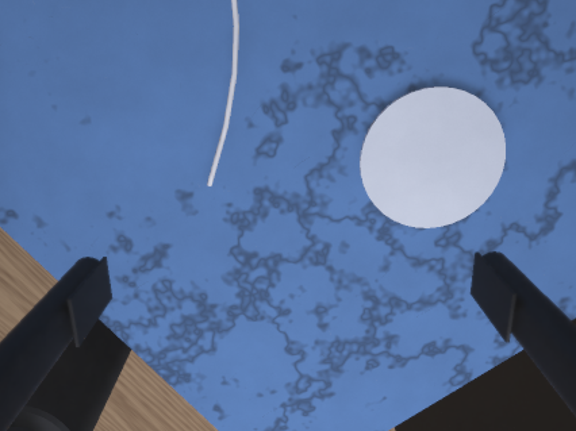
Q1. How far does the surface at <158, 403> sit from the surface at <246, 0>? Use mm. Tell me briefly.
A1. 1193mm

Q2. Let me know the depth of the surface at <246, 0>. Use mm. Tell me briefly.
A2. I'd estimate 289mm.

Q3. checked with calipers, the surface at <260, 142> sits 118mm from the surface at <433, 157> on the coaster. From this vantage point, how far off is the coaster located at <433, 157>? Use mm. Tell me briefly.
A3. 322mm.

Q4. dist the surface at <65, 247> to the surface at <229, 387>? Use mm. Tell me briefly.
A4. It comes to 170mm.

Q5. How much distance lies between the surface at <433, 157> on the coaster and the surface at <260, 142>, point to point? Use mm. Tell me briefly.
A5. I get 118mm.

